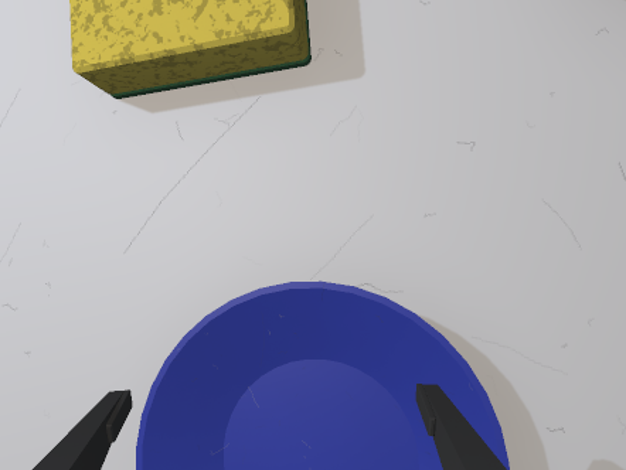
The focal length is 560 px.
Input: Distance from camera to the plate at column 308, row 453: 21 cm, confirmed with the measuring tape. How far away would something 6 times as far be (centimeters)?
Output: 126
